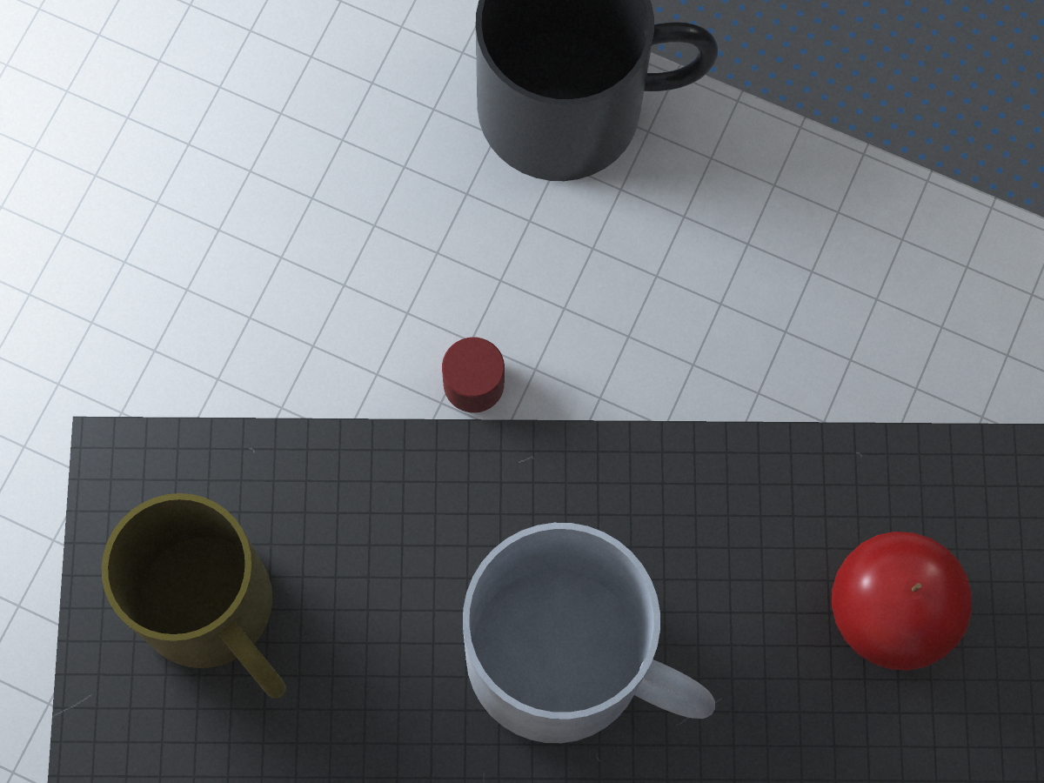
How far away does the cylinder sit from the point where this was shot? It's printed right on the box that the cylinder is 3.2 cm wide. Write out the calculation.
Real size = 3.2 cm (from the question)
Endpoints: (442, 374), (504, 374)
Apparent size = 504 − 442 = 62 px
Focal length ≈ 1980 px
Distance from the camera = focal length × real size / apparent size = 1980 × 3.2 / 62 = 102.2 cm
